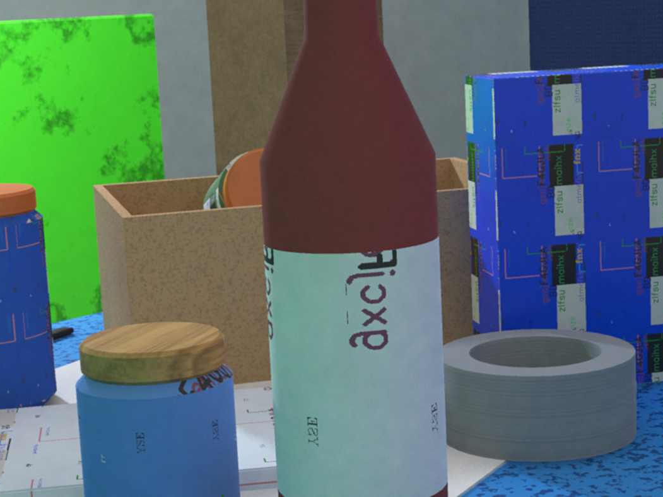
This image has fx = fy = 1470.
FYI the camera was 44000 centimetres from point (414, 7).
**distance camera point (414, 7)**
It looks closer to 536.4 centimetres, so I'd double-check that 44000 centimetres.

